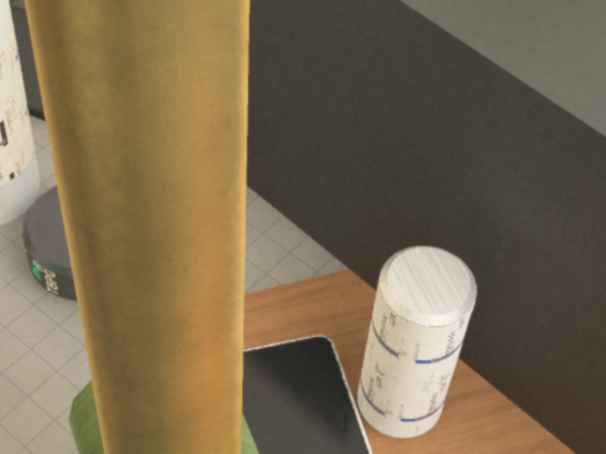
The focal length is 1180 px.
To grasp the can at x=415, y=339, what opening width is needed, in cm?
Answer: The width of the can at x=415, y=339 is 5.1 cm.
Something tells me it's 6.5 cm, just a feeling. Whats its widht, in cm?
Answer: The true width of the can at x=415, y=339 is 5.1 cm.
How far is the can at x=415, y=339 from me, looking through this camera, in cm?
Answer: Along the camera's viewing axis, the can at x=415, y=339 is 63.8 cm out.
